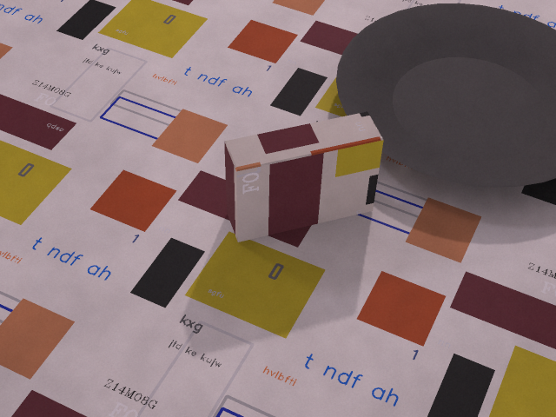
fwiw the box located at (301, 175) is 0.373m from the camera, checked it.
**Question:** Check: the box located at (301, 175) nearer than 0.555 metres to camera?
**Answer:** Yes.

